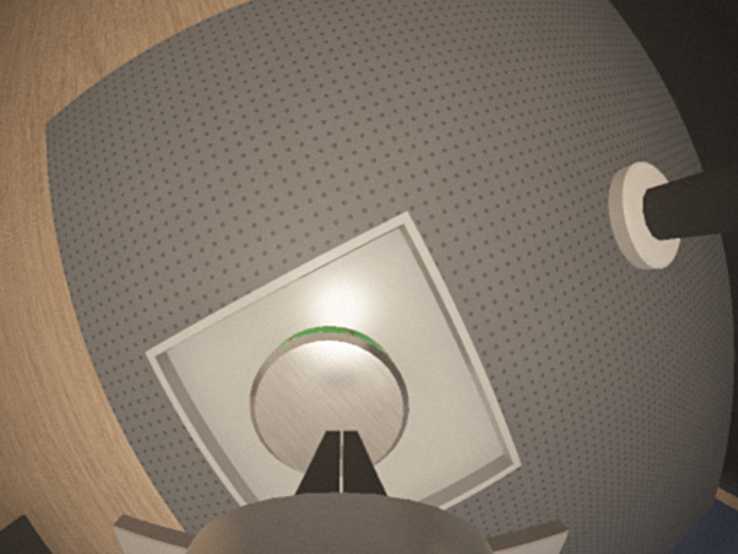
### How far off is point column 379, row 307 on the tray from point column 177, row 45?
25.9 centimeters

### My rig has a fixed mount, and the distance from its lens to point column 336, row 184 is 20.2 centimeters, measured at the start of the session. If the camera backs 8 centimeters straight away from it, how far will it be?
28.2 centimeters

